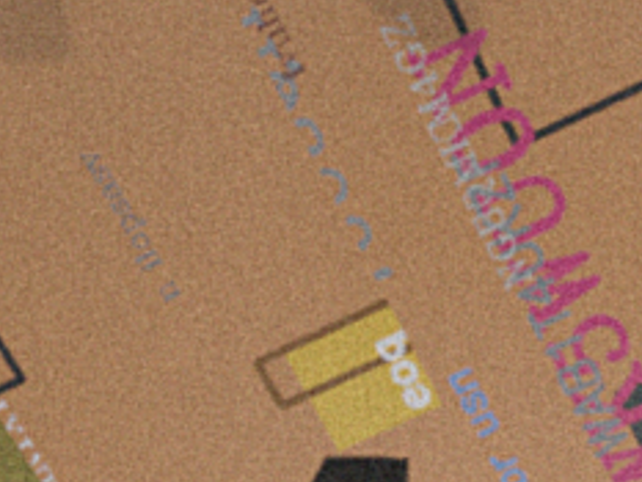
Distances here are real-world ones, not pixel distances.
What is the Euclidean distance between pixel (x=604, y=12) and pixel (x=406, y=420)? 8 centimetres
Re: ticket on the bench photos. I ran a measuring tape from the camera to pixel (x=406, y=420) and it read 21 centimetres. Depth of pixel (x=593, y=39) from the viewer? 19 centimetres
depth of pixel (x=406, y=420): 21 centimetres
